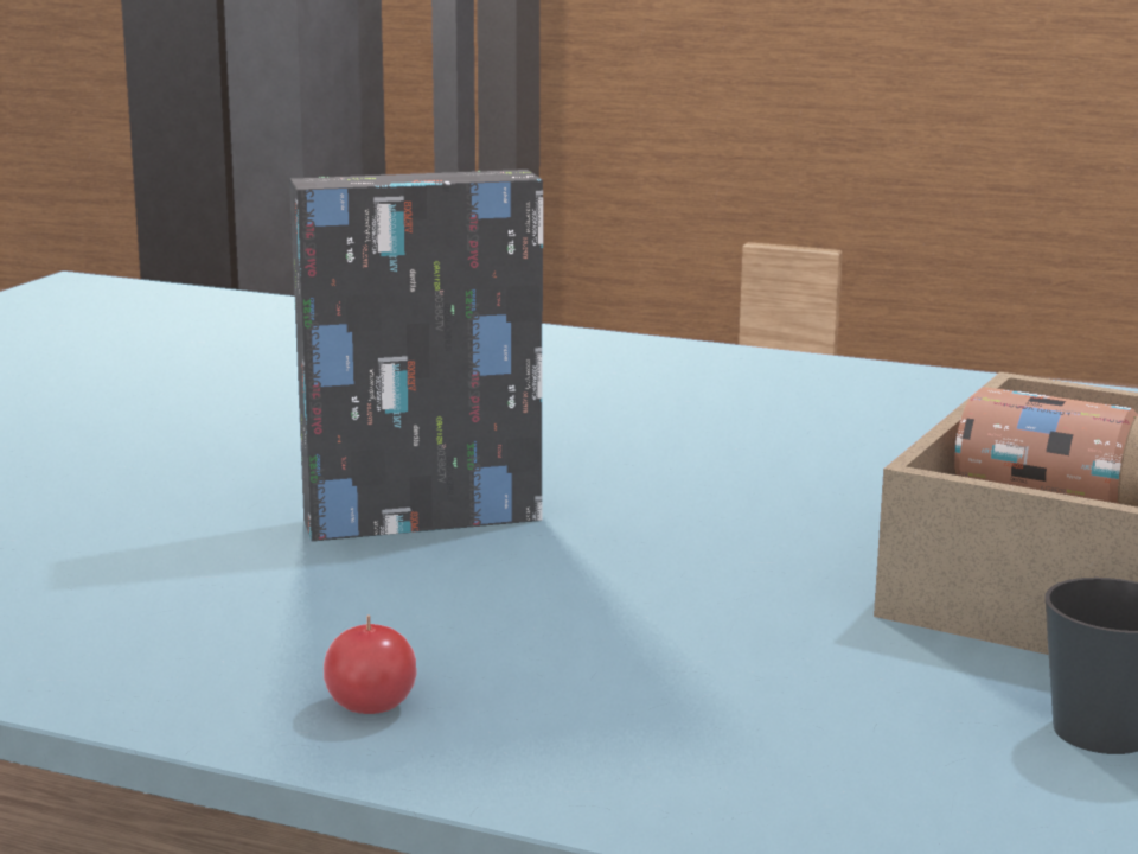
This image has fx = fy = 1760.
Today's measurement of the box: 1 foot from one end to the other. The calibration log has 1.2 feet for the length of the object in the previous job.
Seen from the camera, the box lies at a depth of 5 feet.
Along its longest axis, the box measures 1 foot.
